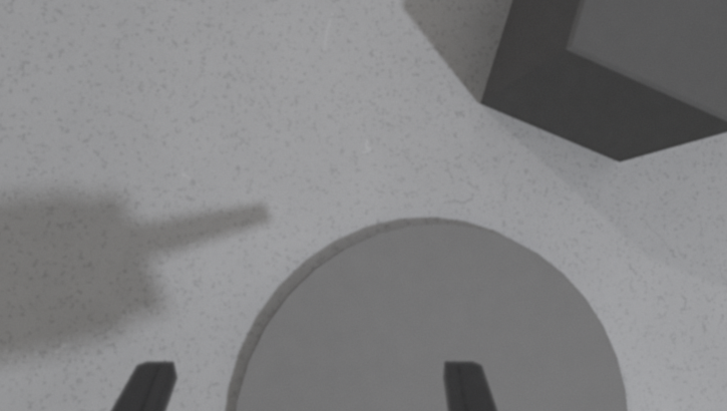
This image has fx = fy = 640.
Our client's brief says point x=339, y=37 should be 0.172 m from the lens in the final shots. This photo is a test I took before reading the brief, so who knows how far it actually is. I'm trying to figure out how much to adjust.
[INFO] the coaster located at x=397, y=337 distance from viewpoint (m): 0.159
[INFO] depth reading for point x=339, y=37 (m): 0.168
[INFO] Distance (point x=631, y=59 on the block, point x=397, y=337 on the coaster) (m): 0.083
